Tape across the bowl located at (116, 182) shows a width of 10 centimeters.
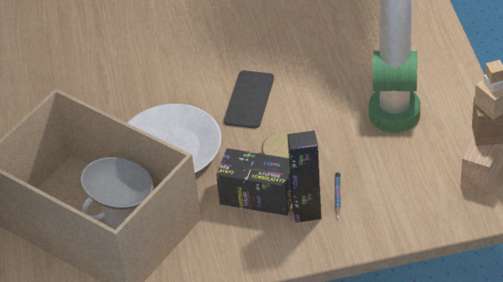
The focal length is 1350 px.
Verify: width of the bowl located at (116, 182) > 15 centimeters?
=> No.
